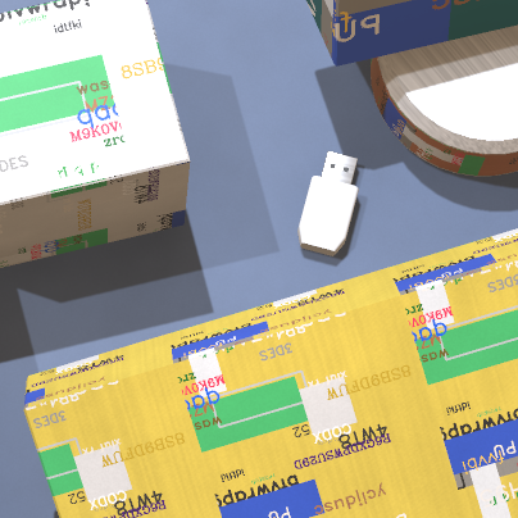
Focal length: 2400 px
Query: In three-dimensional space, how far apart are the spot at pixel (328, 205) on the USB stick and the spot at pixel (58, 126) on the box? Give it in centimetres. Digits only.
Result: 12.4
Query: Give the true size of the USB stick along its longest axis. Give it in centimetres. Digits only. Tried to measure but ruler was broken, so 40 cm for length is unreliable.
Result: 4.1
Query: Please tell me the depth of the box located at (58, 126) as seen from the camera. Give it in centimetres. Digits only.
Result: 85.6
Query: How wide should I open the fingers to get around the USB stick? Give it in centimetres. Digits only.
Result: 1.9
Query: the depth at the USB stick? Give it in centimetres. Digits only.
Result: 91.9
